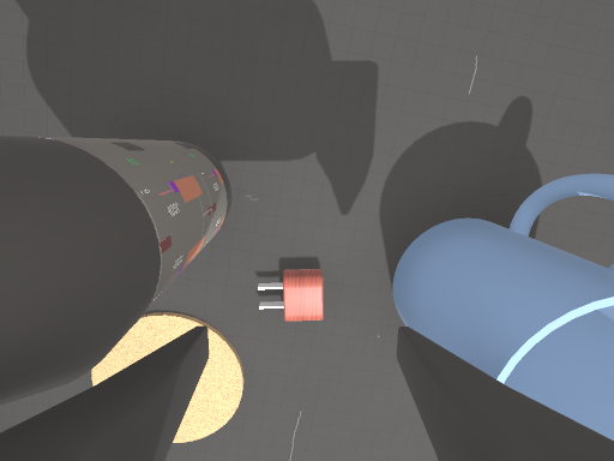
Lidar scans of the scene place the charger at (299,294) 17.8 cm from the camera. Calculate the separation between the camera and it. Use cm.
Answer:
17.8 cm
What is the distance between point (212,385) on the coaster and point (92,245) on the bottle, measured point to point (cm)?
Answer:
17.1 cm
